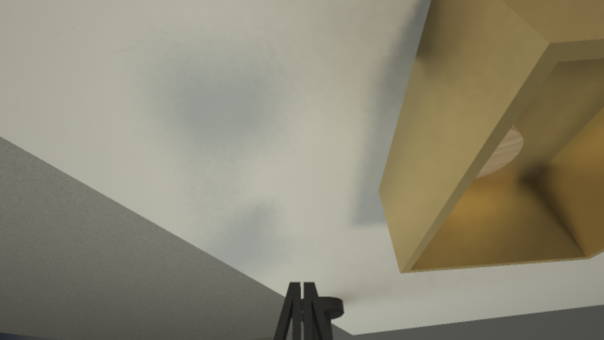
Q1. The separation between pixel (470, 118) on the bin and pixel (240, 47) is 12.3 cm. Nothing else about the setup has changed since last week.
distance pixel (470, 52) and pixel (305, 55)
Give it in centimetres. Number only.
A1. 8.6

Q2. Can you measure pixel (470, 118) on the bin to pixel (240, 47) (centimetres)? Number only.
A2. 12.3

